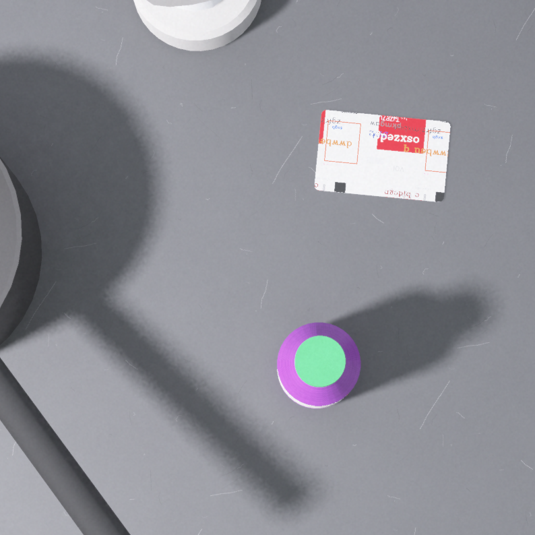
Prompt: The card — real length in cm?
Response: It's about 8.5 cm long.

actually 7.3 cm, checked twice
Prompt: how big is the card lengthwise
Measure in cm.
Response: It's 7.3 cm, as stated.

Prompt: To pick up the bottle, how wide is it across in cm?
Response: 4.3 cm wide.

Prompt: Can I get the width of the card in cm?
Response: 4.6 cm wide.

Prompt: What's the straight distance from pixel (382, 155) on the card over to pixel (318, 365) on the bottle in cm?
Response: Straight line: 15.7 cm.

